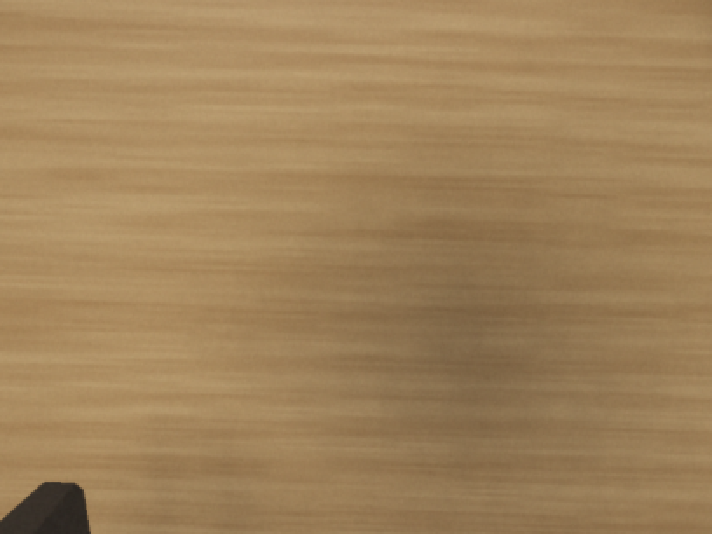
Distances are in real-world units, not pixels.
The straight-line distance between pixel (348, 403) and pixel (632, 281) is 1.8 inches.
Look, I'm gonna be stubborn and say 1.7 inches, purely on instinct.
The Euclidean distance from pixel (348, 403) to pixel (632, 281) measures 1.8 inches.
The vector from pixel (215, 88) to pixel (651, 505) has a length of 3.7 inches.
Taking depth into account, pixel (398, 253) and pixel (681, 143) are 1.7 inches apart.
